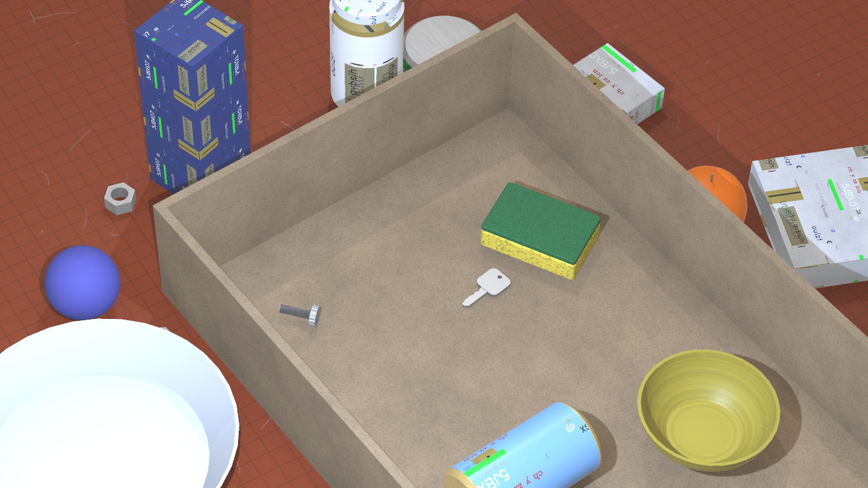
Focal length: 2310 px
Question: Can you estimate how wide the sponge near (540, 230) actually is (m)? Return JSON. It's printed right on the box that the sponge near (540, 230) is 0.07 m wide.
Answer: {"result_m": 0.07}

